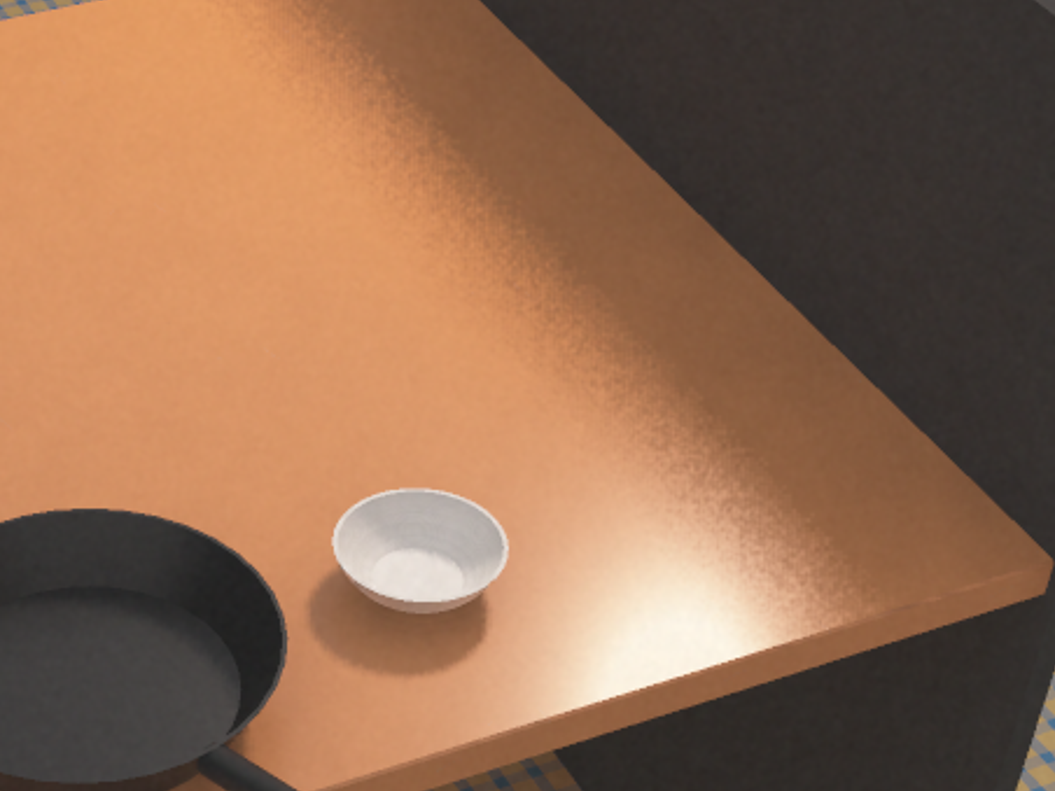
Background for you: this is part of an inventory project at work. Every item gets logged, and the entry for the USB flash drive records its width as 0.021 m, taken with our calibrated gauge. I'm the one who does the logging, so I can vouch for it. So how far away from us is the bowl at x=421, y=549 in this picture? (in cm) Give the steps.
Real size ≈ 10.8 cm
Edge pixels: (334, 550), (507, 550)
Size in the image = 507 - 334 = 173 px
Focal length ≈ 2580 px
Distance = focal length × real size / size in the image = 2580 × 10.8 / 173 = 161.1 cm
